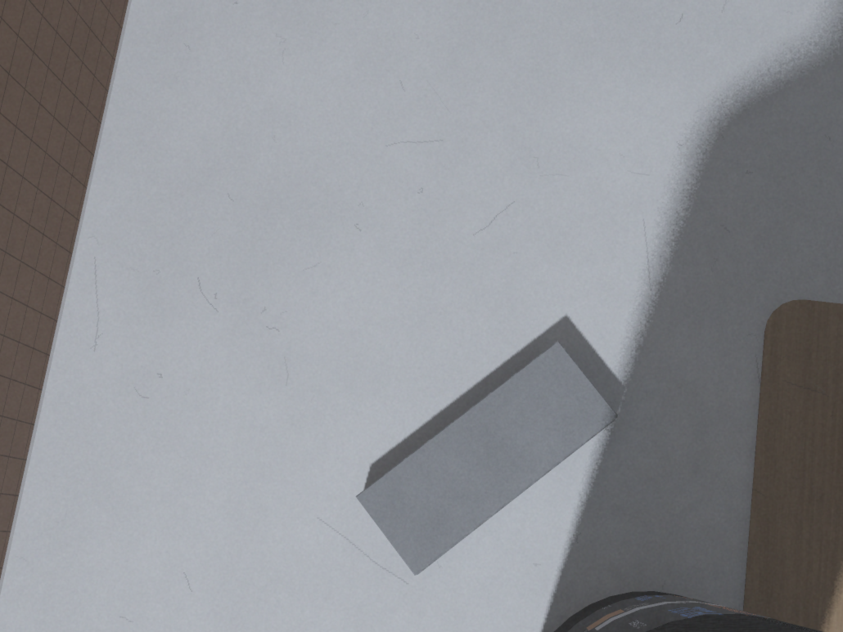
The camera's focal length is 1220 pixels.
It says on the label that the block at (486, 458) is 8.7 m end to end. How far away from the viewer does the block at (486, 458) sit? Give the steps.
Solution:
8.7 m can't be right, so I'll go by the picture.
Actual size: about 8.7 cm
Opposite edges: (385, 536), (589, 379)
Apparent size = sqrt((589 - 385)^2 + (536 - 379)^2) = 257 px
Distance = focal length * actual size / apparent size = 1220 * 8.7 / 257 = 41.3 cm
